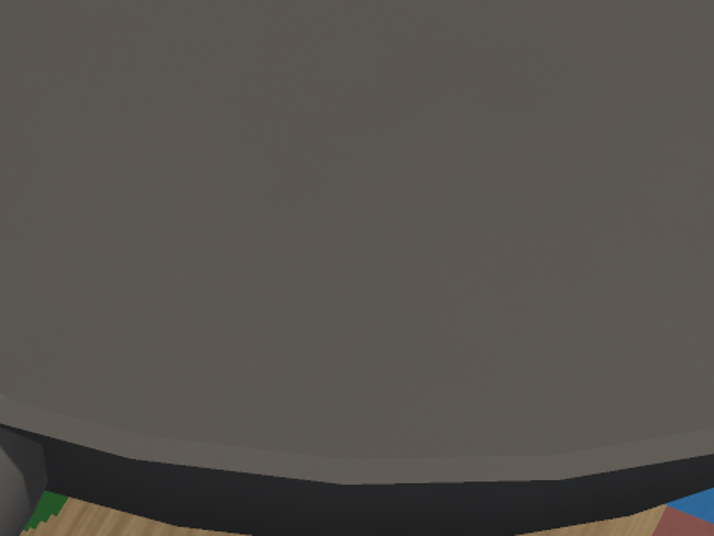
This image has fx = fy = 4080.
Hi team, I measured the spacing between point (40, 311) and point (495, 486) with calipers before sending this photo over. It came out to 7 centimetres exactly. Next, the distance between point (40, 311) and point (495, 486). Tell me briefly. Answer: Straight-line distance, point (40, 311) to point (495, 486): 7 centimetres.
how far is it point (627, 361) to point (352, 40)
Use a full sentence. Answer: Measured point to point, point (627, 361) and point (352, 40) are 5 centimetres apart.
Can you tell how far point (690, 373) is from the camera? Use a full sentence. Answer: Point (690, 373) is at a depth of 41 centimetres.
